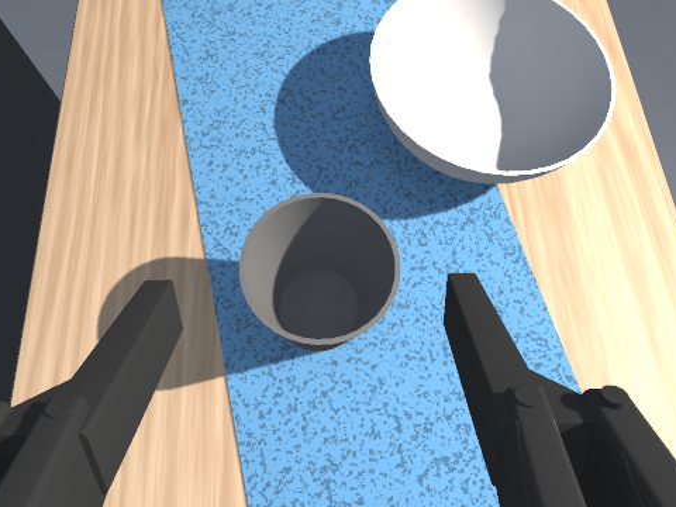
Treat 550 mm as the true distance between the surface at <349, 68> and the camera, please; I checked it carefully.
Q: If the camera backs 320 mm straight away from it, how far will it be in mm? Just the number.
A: 870
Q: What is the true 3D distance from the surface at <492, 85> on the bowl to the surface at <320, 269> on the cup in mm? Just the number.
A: 281
